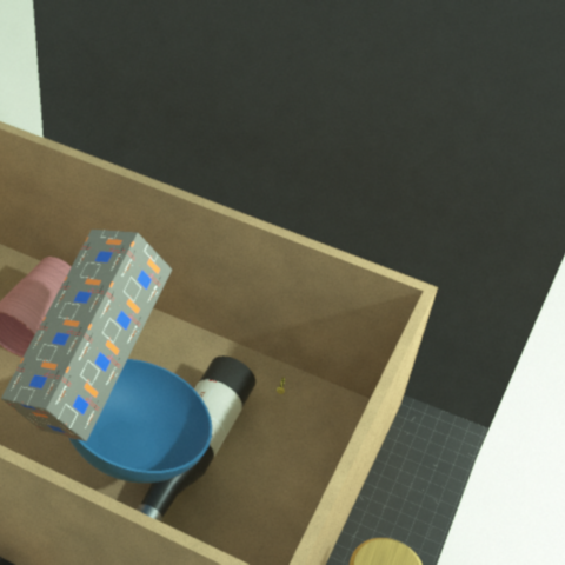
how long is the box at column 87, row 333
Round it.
22 centimeters.
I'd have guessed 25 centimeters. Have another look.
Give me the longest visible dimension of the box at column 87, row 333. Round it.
22 centimeters.
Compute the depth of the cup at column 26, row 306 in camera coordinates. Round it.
139 centimeters.
